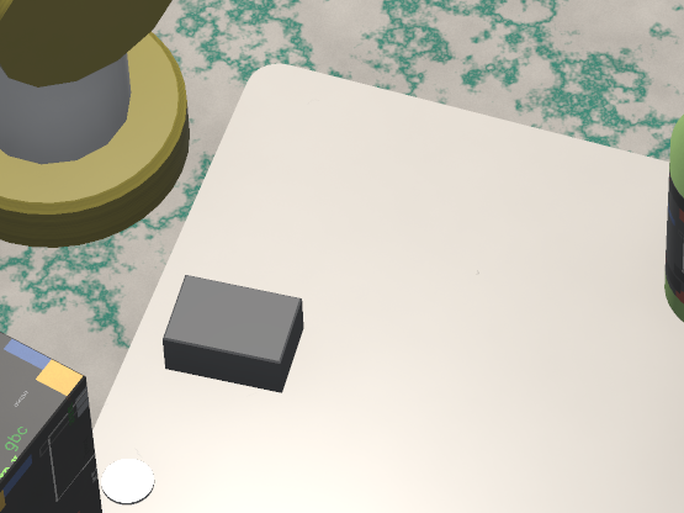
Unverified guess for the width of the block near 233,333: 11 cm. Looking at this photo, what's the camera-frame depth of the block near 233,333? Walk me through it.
Real size ≈ 6.0 cm
Opposite edges: (169, 320), (296, 346)
Size in the image = √((296 − 169)² + (346 − 320)²) = 130 px
Focal length ≈ 5000 px
Distance from the camera = focal length × real size / size in the image = 5000 × 6.0 / 130 = 230.8 cm
